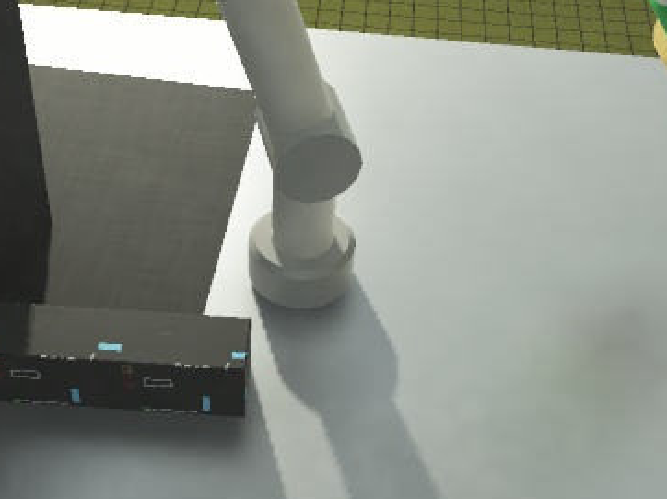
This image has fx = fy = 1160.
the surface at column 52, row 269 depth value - 765 mm
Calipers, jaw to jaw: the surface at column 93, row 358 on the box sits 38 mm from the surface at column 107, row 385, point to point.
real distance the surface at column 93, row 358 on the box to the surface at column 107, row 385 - 38 mm
